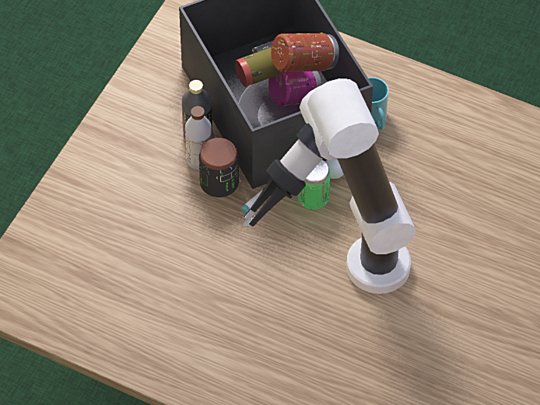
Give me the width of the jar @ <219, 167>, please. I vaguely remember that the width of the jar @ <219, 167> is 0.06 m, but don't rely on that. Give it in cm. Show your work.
Distance ≈ 467.7 cm
Endpoints: (199, 167), (238, 167)
Span in pixels = 238 - 199 = 39 px
Focal length ≈ 2070 px
Real span = distance × span in pixels / focal length = 467.7 × 39 / 2070 = 8.8 cm
